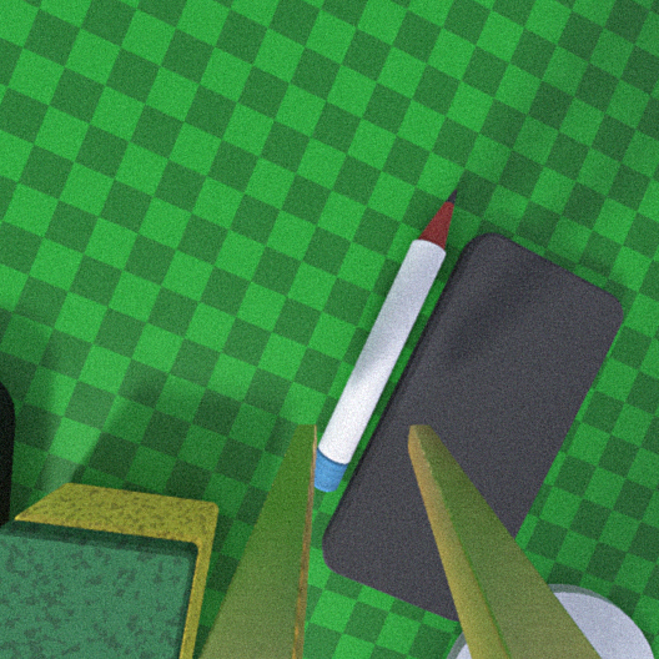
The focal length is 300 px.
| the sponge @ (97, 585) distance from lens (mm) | 91 |
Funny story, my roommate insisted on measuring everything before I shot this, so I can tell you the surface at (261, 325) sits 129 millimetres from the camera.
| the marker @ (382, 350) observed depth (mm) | 118 |
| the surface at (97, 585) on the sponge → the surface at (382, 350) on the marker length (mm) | 126 |
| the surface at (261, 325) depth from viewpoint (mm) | 129 |
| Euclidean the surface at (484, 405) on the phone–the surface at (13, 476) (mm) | 201 |
